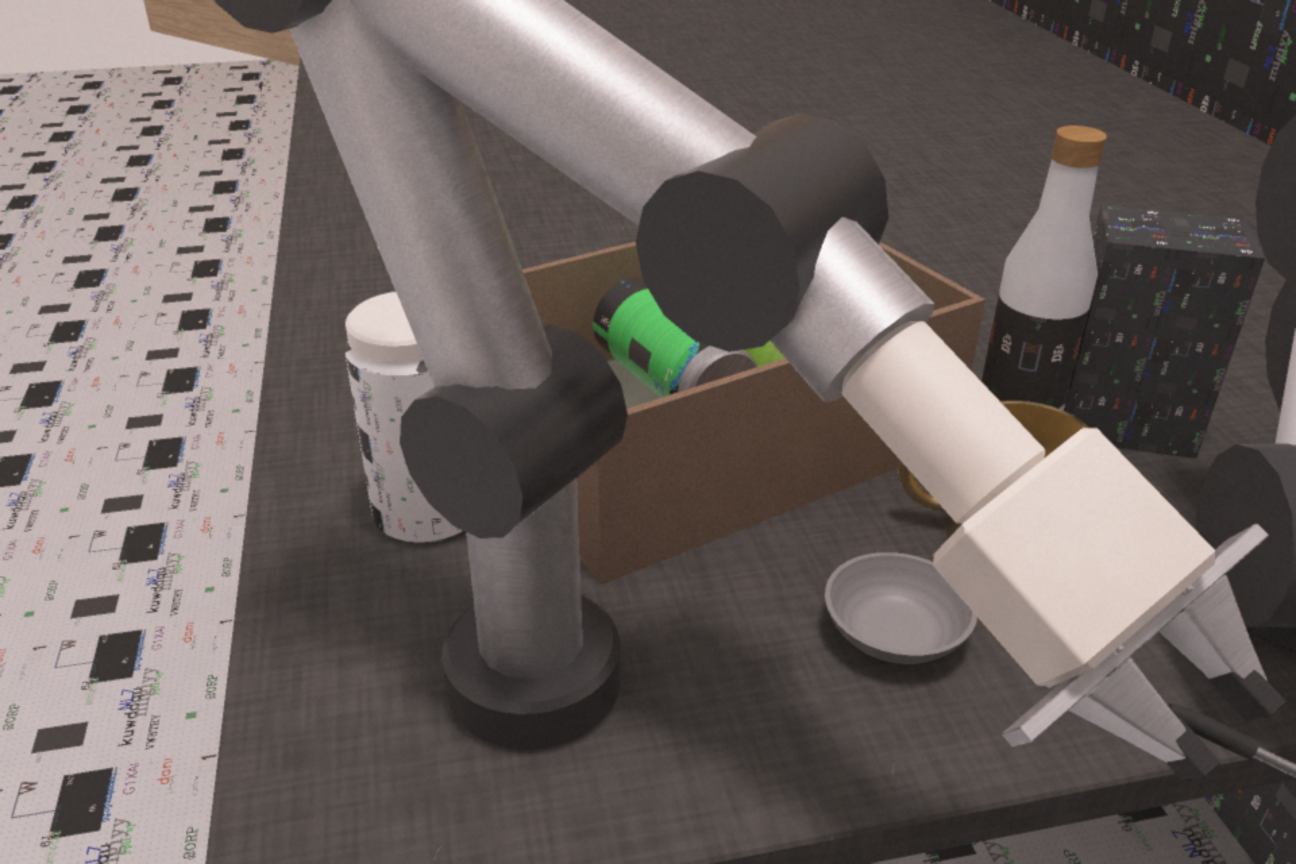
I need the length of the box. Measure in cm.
17
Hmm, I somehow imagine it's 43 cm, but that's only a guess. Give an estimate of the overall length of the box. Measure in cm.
17
